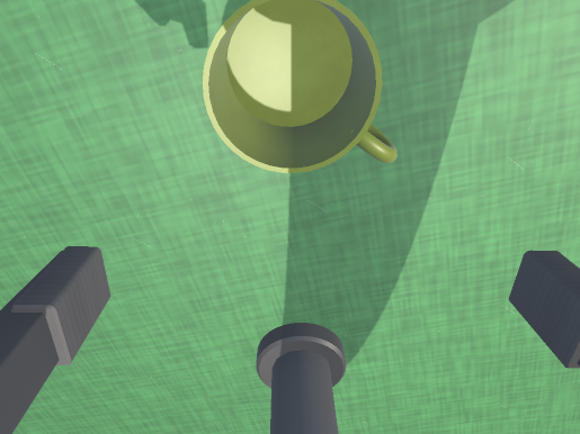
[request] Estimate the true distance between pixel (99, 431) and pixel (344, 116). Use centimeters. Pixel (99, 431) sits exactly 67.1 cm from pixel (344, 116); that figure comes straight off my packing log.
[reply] 67.1
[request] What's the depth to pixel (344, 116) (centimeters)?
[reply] 33.4
